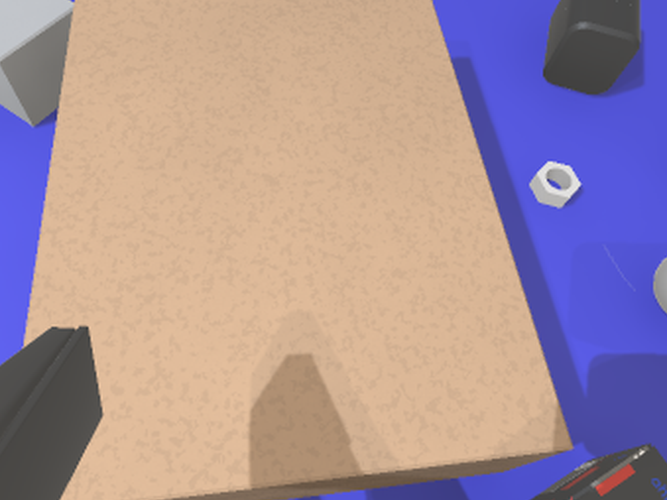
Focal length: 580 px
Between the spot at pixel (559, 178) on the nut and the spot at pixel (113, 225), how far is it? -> 17.9 cm
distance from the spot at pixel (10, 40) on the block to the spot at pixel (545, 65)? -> 22.5 cm
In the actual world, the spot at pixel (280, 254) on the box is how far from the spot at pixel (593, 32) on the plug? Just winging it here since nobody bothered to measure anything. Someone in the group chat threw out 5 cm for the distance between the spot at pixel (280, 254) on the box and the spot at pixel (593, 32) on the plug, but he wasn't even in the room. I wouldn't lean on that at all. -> 17.5 cm
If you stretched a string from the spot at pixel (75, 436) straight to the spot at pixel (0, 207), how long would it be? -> 16 cm
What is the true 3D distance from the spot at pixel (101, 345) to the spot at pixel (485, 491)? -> 12.5 cm
